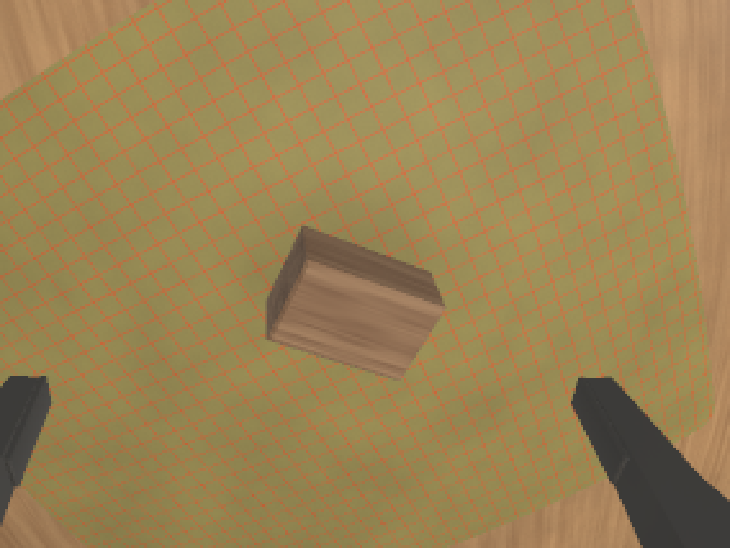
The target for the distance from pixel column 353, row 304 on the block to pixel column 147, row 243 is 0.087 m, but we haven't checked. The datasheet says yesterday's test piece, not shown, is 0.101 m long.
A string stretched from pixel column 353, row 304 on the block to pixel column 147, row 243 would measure 0.085 m.
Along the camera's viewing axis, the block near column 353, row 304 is 0.25 m out.
